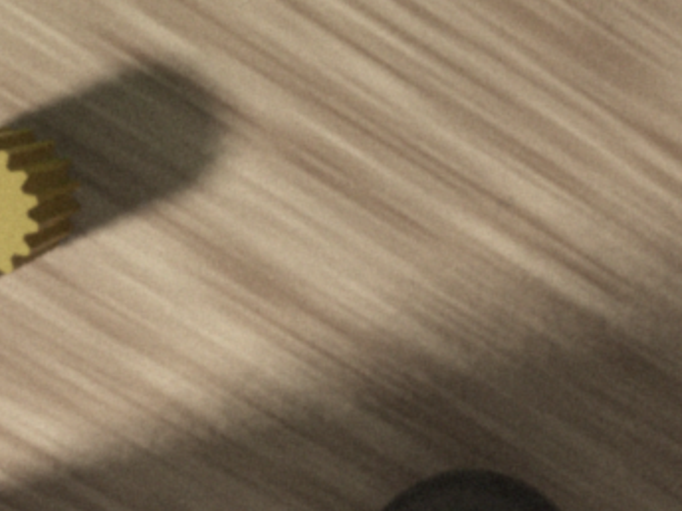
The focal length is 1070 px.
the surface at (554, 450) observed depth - 20.2 cm
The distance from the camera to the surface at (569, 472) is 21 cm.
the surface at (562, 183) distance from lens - 20 cm
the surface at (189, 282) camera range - 20.8 cm
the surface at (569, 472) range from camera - 21 cm
